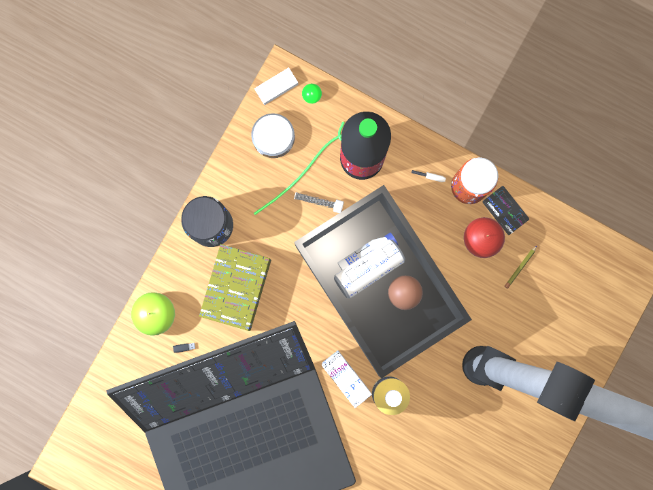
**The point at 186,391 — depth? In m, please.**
1.87 m

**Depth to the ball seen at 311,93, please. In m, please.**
1.99 m

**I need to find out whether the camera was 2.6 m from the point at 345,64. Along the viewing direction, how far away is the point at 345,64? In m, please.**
2.83 m

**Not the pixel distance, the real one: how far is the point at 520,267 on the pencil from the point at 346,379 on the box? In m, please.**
0.44 m

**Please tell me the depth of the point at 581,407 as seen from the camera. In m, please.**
1.38 m

